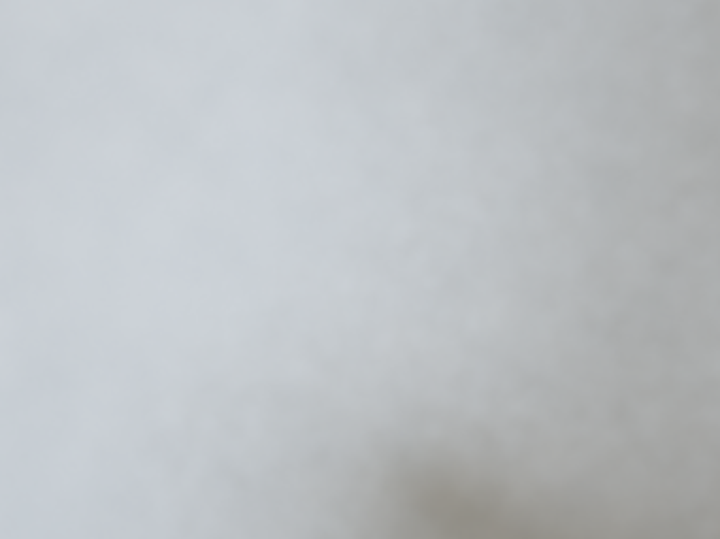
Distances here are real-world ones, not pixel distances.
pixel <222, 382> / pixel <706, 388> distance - 8.1cm.
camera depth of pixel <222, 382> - 19.3cm.
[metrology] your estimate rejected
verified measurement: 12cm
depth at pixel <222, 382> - 12cm.
